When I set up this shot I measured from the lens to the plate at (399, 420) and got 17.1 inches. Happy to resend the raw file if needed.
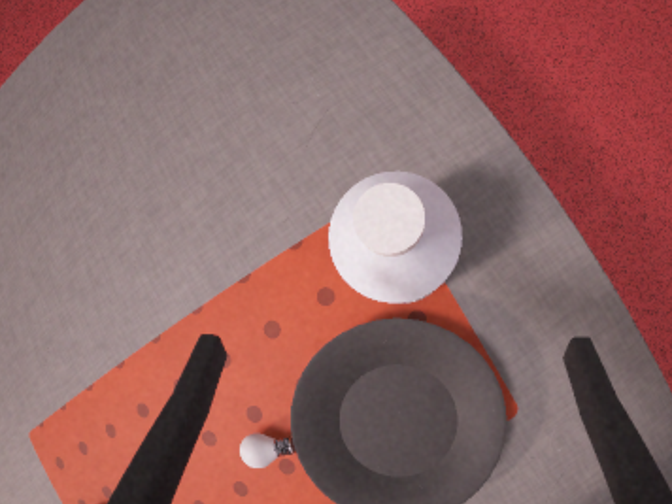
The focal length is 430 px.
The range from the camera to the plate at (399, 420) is 17.1 inches.
